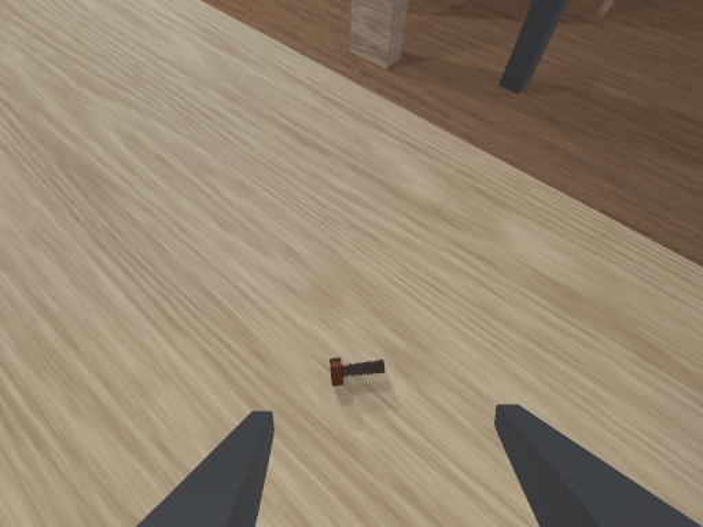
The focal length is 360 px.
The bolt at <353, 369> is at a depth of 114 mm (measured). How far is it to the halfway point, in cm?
5.7 centimetres.
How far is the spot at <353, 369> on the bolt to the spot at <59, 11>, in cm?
Around 29.8 centimetres.
